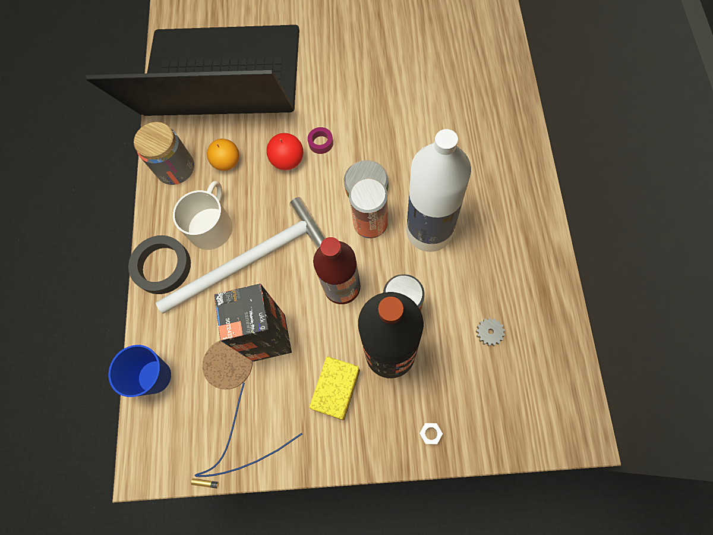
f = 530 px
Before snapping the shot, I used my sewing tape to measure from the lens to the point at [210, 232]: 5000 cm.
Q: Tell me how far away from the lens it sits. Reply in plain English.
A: I think there's been a mix-up: it looks like 94.8 cm, not 5000 cm.
